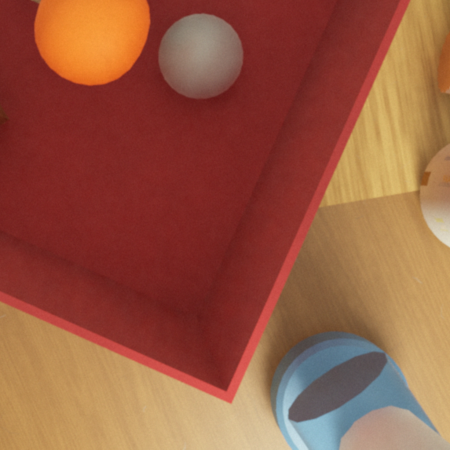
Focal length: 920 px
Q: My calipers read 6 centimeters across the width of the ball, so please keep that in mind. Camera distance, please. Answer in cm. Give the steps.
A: Physical size ≈ 6.0 cm (given)
Edge pixels: (159, 56), (242, 56)
Apparent size = 242 − 159 = 83 px
Depth = focal length × physical size / apparent size = 920 × 6.0 / 83 = 66.5 cm
